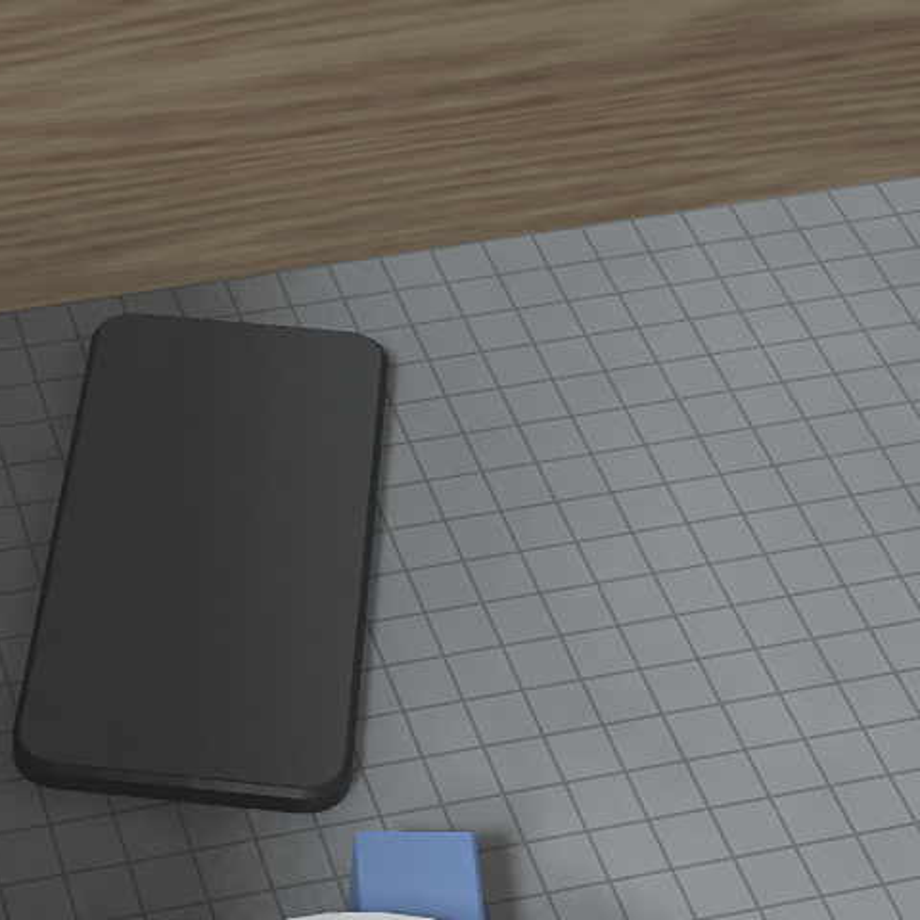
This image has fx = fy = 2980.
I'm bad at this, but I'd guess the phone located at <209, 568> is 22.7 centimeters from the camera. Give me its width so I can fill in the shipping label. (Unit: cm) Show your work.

Depth ≈ 68.9 cm
Edge pixels: (50, 547), (369, 576)
Size in the image = √((369 − 50)² + (576 − 547)²) = 320 px
Physical size = depth × size in the image / focal length = 68.9 × 320 / 2980 = 7.4 cm
